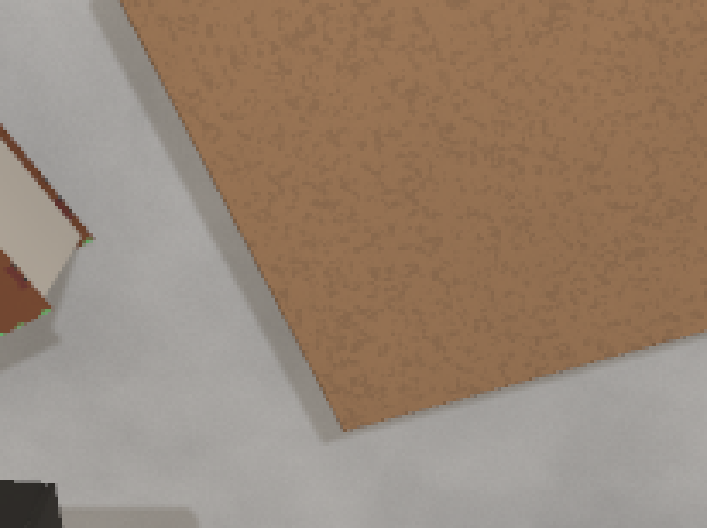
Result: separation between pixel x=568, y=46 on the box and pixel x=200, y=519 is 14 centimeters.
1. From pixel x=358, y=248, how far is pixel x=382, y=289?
Around 0.9 centimeters
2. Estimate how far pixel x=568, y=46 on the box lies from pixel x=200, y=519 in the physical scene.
14 centimeters
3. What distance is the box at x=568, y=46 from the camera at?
Around 16.6 centimeters
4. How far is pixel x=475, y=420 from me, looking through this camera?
Around 23.3 centimeters
